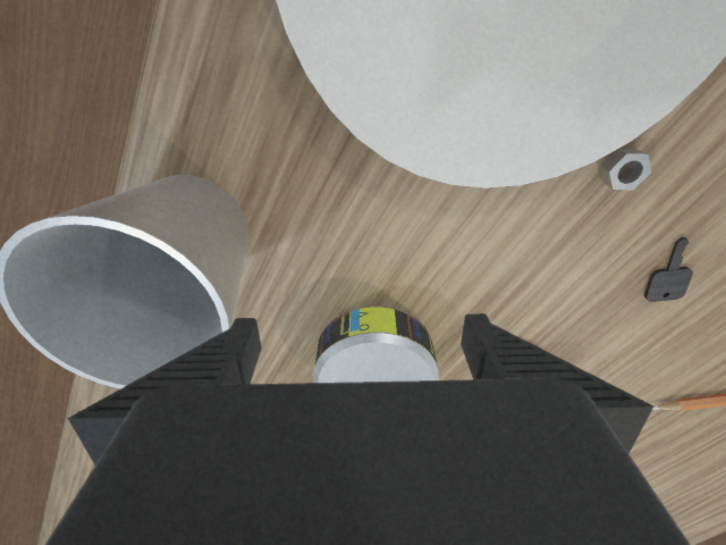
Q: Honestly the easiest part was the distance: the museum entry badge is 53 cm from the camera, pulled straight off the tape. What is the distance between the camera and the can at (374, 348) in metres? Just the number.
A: 0.238
